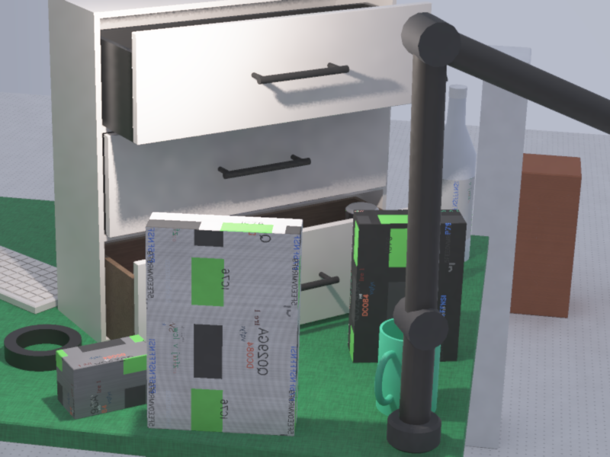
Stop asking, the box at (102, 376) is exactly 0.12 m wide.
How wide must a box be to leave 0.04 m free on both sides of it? 0.2 m.
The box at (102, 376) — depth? 1.87 m.
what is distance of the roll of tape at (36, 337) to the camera 2.08 m.
